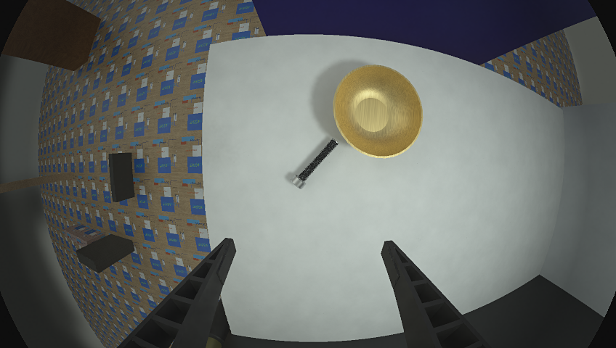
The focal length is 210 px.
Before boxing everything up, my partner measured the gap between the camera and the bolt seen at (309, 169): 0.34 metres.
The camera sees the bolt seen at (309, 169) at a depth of 0.34 metres.
